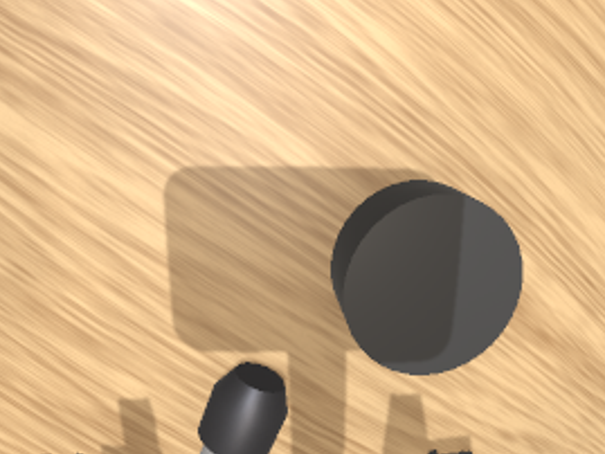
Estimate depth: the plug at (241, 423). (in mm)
Roughly 112 mm.
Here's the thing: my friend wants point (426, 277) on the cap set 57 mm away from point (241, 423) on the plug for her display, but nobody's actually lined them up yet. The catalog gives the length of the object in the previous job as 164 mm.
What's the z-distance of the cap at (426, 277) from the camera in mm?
Close to 108 mm.
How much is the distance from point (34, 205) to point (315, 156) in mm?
It's about 69 mm.
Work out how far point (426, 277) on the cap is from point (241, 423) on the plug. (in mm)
53 mm or so.
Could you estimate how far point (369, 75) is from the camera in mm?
Approximately 114 mm.
